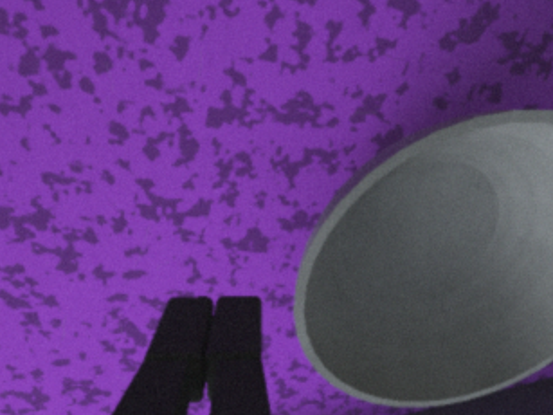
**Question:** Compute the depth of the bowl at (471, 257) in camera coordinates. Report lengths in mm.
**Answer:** Around 162 mm.

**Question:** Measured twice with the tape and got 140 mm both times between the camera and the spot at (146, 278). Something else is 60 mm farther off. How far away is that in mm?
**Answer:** 200 mm.

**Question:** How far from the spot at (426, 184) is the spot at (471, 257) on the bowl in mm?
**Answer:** Around 37 mm.

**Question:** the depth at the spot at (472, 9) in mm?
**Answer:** Around 115 mm.

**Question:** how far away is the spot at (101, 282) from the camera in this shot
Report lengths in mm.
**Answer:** Around 138 mm.

